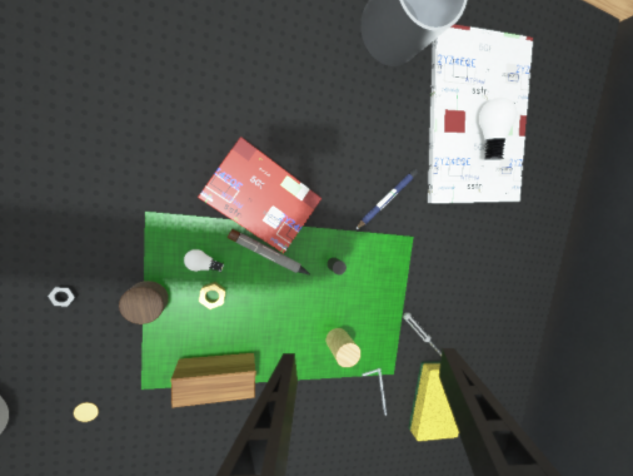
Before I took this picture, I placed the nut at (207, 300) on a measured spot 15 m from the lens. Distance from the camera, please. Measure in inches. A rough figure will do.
About 15 in, going by the photo. Is 15 m a typo?
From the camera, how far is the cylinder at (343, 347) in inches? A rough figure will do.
Estimated at 15 in.
